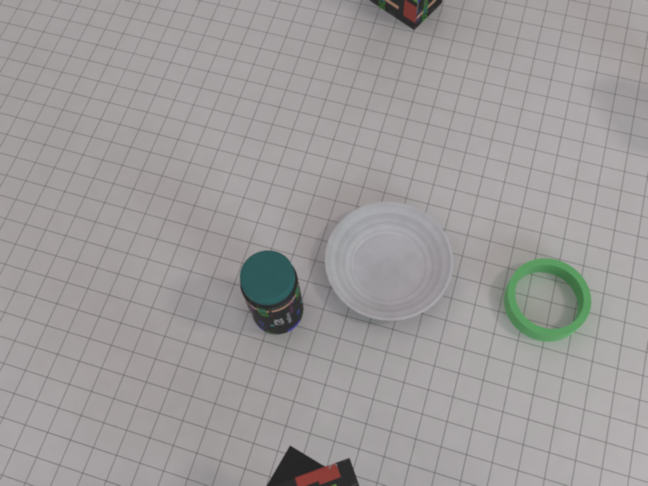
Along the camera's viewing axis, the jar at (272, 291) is 71.4 cm out.
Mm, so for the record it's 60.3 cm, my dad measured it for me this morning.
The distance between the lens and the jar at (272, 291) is 60.3 cm.
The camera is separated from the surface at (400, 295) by 70.1 cm.
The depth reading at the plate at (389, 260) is 71.6 cm.
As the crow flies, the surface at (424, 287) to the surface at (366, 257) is 6.7 cm.
